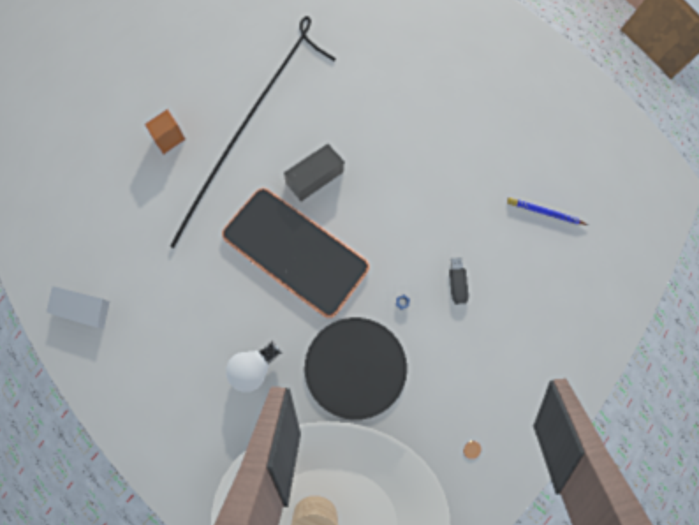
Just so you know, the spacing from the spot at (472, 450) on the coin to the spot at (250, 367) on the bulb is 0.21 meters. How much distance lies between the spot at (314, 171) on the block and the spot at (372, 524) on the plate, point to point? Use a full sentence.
The vector from the spot at (314, 171) on the block to the spot at (372, 524) on the plate has a length of 0.323 meters.

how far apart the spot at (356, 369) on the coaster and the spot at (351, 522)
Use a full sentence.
The segment joining the spot at (356, 369) on the coaster and the spot at (351, 522) has a length of 0.141 meters.

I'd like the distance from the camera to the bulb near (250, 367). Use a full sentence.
The z-distance from the camera to the bulb near (250, 367) is 0.292 meters.

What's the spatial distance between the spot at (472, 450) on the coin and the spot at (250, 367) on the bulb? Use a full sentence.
The segment joining the spot at (472, 450) on the coin and the spot at (250, 367) on the bulb has a length of 0.21 meters.

